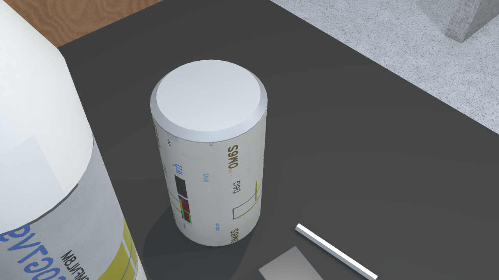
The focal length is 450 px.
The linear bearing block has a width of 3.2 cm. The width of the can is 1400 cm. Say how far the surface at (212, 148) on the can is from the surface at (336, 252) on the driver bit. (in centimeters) Around 13.5 cm.
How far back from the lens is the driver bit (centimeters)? Around 31.6 cm.
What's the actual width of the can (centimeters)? 1400 cm can't be right. It looks like about 6.3 cm.
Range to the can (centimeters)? Around 23.7 cm.
